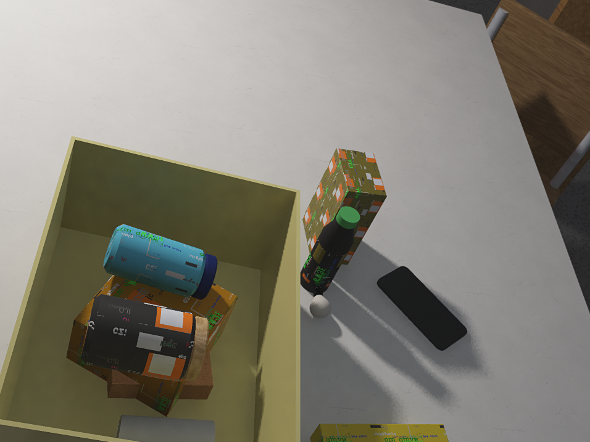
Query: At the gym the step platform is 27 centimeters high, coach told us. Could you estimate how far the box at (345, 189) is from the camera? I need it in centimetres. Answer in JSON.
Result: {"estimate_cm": 112.3}
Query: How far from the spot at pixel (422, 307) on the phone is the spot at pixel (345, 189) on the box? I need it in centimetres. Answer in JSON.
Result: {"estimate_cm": 23.5}
